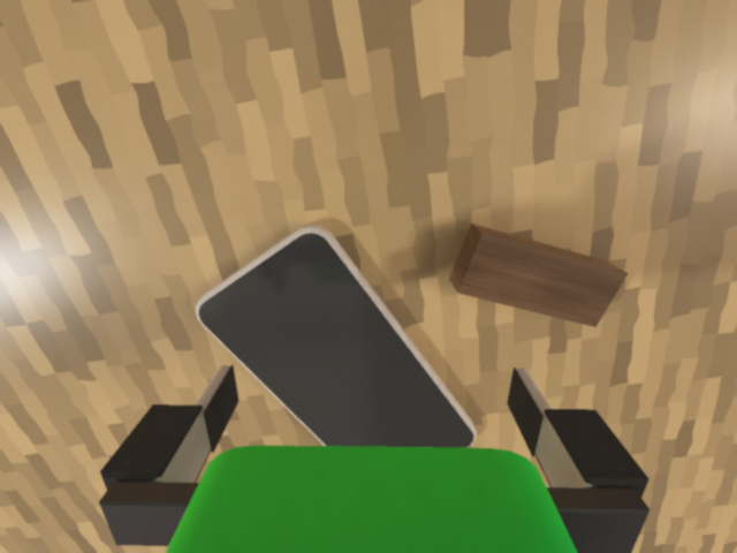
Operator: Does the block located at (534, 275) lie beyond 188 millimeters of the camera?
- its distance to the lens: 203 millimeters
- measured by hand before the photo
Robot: Yes.
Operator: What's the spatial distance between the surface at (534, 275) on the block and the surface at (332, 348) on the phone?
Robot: 125 millimeters.
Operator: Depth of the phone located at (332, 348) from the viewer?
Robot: 228 millimeters.
